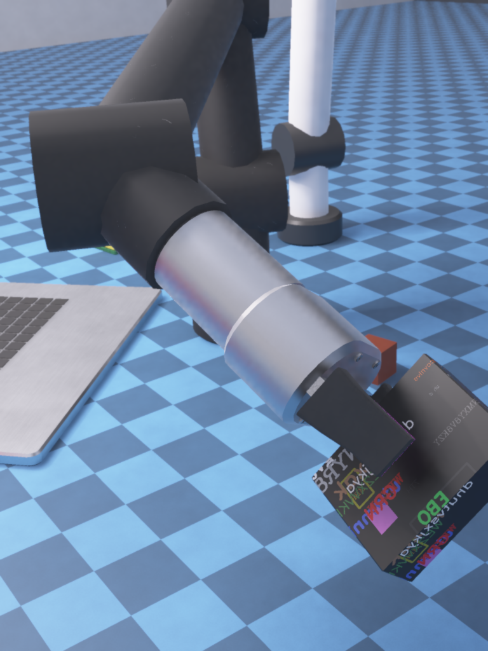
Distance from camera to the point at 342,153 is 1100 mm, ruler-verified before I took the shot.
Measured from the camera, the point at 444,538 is 398 mm away.
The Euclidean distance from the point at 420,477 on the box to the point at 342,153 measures 765 mm.
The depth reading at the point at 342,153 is 1100 mm.
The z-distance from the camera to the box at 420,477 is 395 mm.
